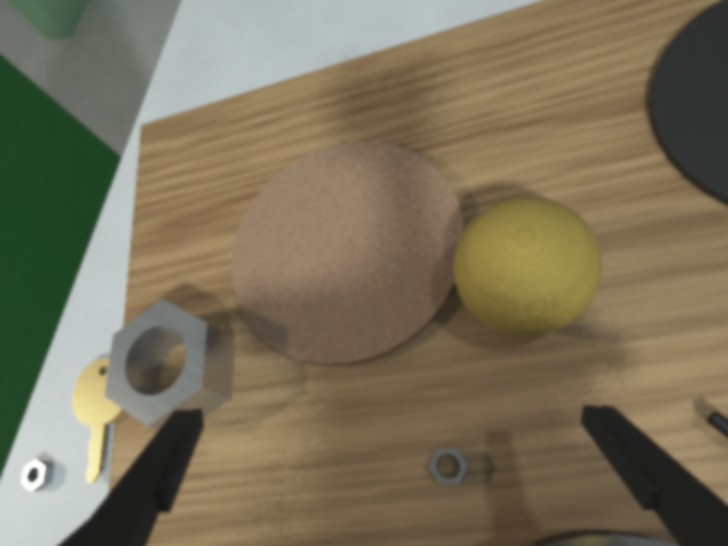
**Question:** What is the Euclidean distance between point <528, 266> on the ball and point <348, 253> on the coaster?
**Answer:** 7.2 cm

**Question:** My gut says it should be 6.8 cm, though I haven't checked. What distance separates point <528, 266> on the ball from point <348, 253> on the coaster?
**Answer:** 7.2 cm

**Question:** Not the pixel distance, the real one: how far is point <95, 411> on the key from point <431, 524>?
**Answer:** 13 cm

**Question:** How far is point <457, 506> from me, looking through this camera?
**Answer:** 15.7 cm

